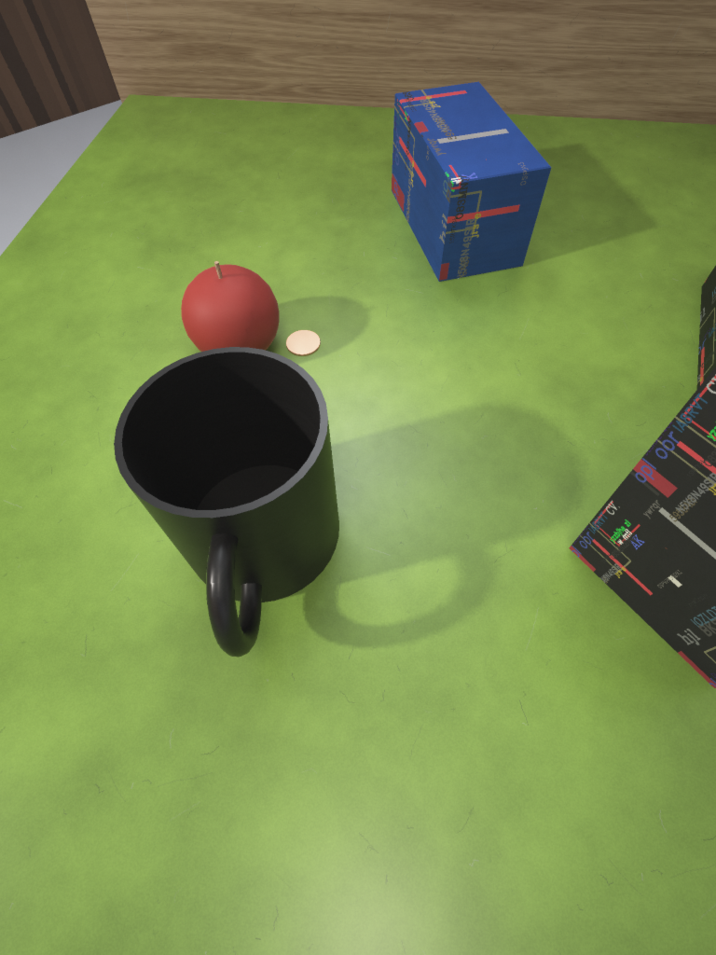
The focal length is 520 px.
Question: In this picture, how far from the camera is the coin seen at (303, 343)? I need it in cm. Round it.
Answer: 35 cm.

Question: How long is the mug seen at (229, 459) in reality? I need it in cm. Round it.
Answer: 12 cm.

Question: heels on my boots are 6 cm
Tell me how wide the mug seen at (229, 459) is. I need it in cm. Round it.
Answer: 7 cm.

